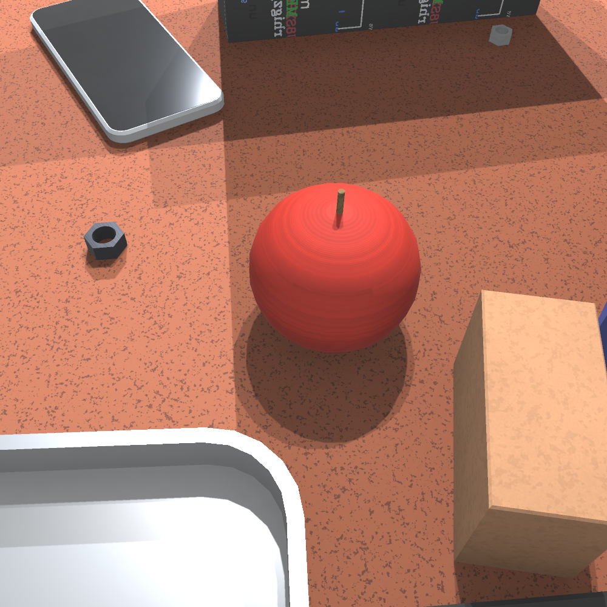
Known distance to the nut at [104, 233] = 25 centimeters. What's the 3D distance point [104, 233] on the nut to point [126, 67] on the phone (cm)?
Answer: 10.1 centimeters
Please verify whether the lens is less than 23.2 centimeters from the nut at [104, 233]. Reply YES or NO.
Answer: NO
